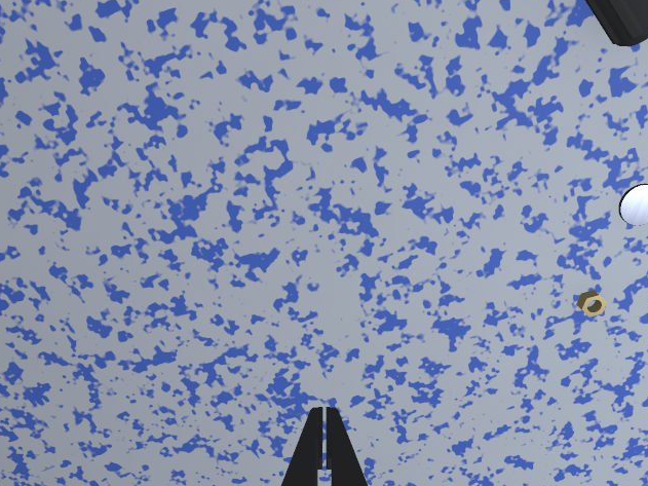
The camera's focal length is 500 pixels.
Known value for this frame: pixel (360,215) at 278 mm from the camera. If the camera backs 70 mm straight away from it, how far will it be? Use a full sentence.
It works out to 348 mm.
